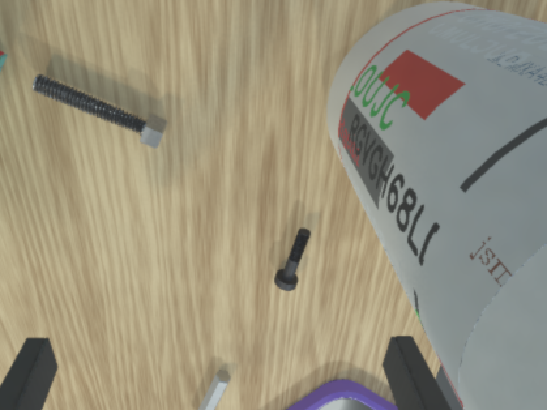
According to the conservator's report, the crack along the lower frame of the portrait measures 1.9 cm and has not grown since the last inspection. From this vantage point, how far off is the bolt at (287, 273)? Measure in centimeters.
13.6

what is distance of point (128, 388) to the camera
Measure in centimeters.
17

